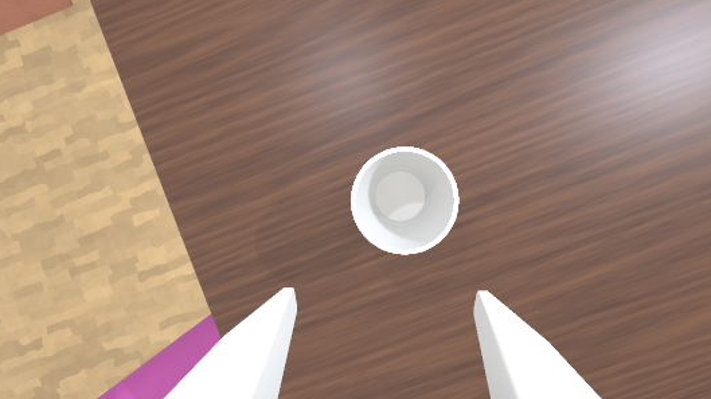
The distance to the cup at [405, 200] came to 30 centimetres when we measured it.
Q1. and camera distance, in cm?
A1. 30

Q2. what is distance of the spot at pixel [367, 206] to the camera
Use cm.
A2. 26.4

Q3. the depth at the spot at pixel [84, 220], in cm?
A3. 131.7

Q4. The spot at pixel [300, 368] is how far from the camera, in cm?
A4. 31.9

